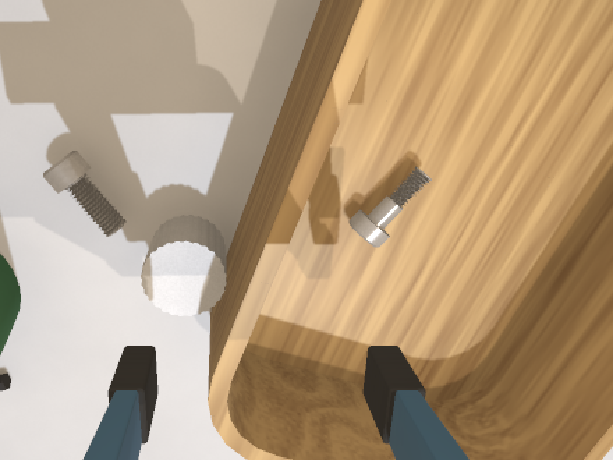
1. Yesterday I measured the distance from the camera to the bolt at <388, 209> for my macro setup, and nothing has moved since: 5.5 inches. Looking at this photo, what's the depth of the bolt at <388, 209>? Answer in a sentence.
The camera is separated from the bolt at <388, 209> by 5.5 inches.
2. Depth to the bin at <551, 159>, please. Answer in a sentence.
The distance between the lens and the bin at <551, 159> is 6 inches.
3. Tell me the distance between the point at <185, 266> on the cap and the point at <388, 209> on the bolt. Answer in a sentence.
A string stretched from the point at <185, 266> on the cap to the point at <388, 209> on the bolt would measure 2.4 inches.
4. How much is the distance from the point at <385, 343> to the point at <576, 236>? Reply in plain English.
Straight-line distance, the point at <385, 343> to the point at <576, 236>: 2.8 inches.
